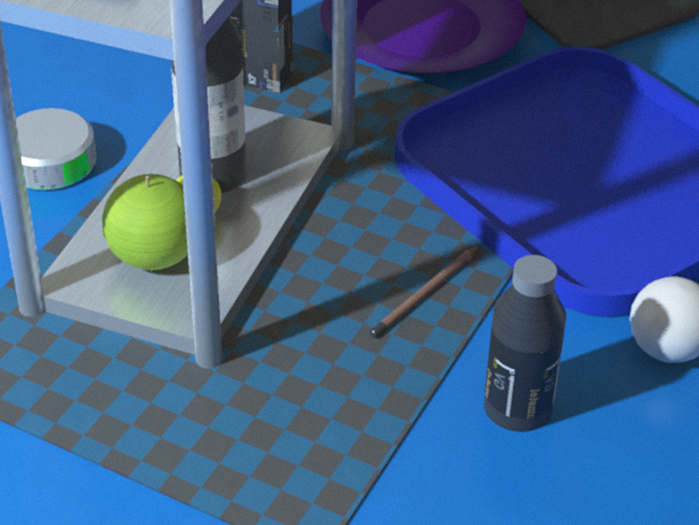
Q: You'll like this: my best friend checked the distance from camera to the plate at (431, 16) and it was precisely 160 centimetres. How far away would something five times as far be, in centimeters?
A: 800 centimetres.
